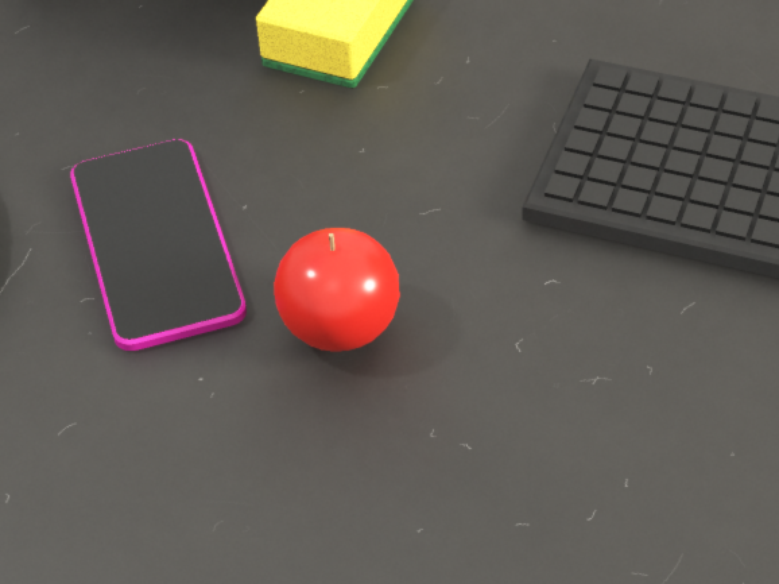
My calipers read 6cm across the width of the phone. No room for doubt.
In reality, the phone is 6cm wide.
